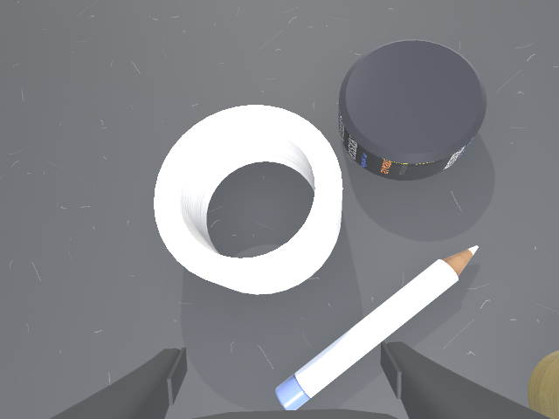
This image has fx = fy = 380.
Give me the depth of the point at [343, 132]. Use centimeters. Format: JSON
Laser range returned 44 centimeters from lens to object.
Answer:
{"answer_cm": 44}
